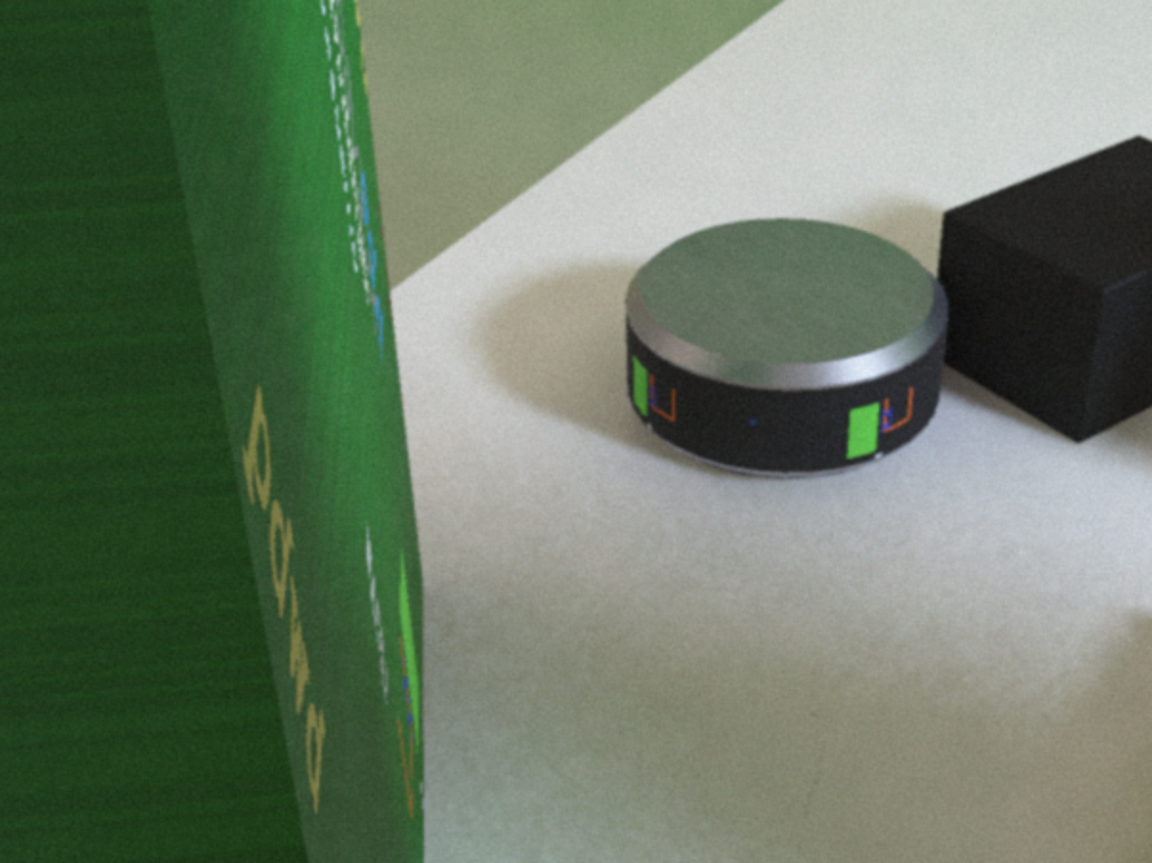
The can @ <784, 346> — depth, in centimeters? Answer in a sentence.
In camera coordinates, the can @ <784, 346> has a depth of 40.8 centimeters.
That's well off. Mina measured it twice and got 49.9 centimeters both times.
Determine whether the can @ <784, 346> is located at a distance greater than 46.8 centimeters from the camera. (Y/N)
Y
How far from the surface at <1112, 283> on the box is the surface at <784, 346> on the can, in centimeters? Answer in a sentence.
Measured point to point, the surface at <784, 346> on the can and the surface at <1112, 283> on the box are 10.1 centimeters apart.
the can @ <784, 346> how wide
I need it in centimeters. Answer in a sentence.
For the can @ <784, 346>, the width is 9.9 centimeters.
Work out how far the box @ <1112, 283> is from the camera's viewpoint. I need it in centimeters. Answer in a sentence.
The range from the camera to the box @ <1112, 283> is 49.7 centimeters.
